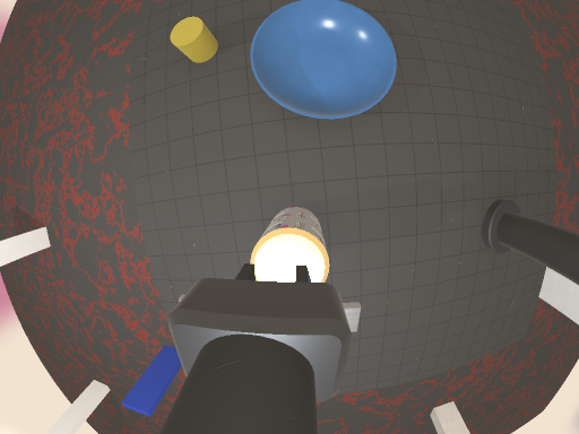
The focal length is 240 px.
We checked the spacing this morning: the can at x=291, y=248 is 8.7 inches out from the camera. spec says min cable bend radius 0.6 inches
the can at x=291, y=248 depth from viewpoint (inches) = 8.7
